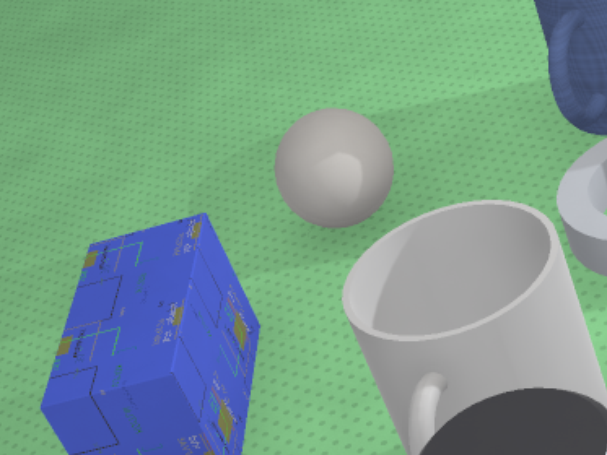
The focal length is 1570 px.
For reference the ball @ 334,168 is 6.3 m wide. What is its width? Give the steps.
6.3 m can't be right, so I'll go by the picture.
Depth ≈ 84.5 cm
Edge pixels: (275, 167), (393, 167)
Size in pixels = 393 − 275 = 118 px
Real size = depth × size in pixels ÷ focal length = 84.5 × 118 ÷ 1570 = 6.4 cm
